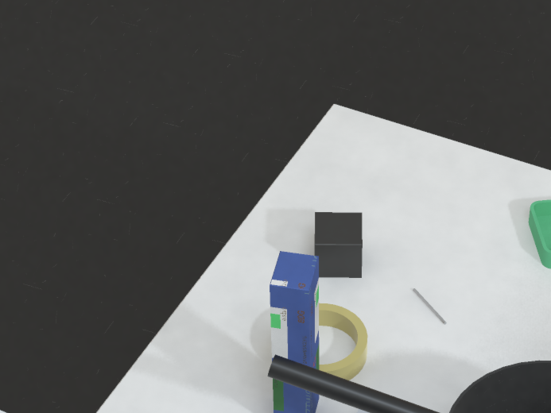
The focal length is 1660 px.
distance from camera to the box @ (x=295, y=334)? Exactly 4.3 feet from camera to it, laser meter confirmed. 4.3 feet.
